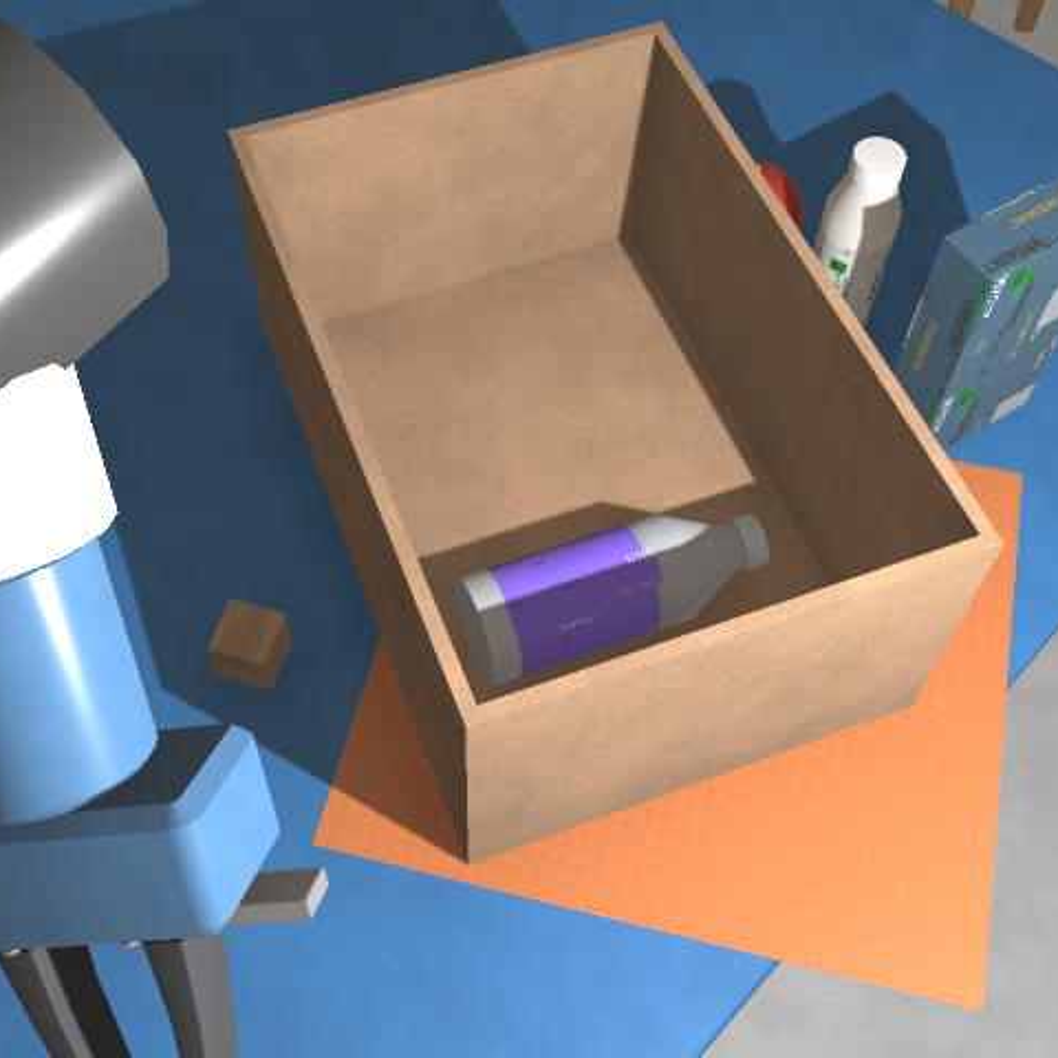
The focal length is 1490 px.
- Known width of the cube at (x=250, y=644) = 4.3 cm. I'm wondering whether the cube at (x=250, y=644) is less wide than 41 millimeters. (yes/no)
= no
